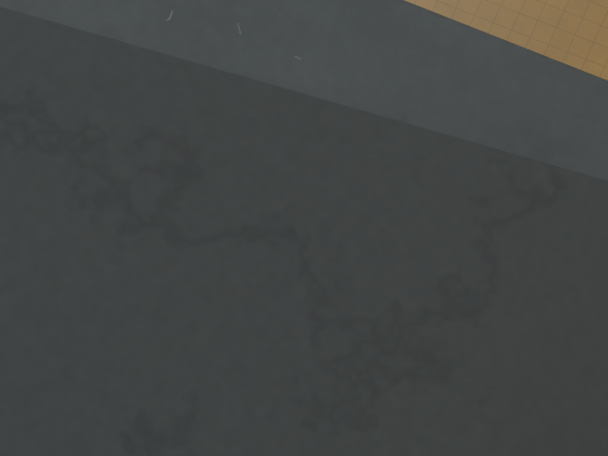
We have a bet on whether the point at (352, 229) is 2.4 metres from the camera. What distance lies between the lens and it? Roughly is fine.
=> approx. 1.9 metres
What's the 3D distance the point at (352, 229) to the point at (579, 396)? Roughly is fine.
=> approx. 0.1 metres
